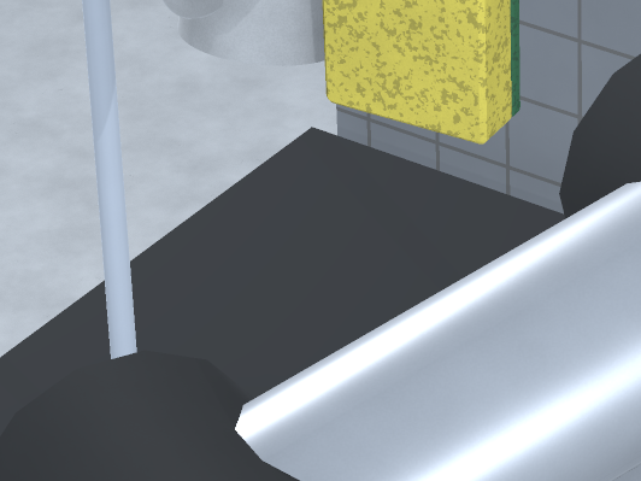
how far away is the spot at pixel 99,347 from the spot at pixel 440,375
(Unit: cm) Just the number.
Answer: 74.3
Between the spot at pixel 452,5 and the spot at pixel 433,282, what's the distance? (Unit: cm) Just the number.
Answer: 39.8
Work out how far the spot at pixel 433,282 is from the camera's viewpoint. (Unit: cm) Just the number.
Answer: 190.5
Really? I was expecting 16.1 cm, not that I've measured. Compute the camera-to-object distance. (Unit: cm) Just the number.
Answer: 190.5
